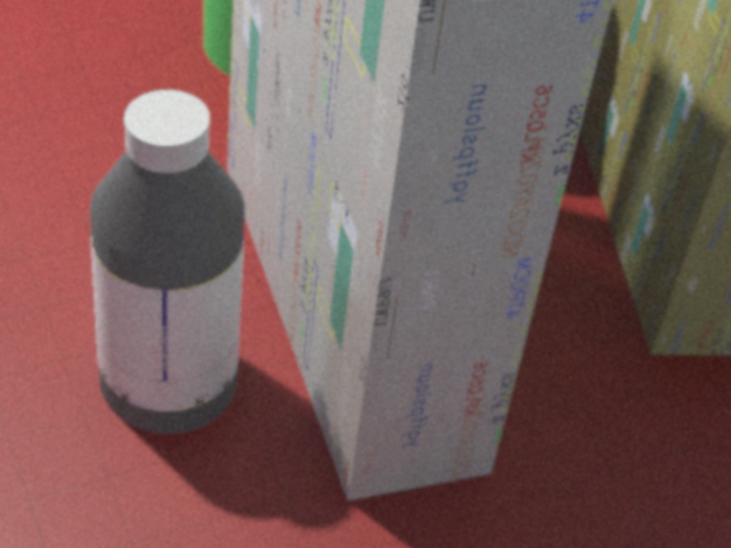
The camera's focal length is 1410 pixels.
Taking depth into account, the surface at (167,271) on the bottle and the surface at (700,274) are 22.6 centimeters apart.
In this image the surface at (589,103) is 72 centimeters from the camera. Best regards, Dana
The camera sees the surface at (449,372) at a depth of 52.6 centimeters.
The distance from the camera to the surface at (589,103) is 72 centimeters.
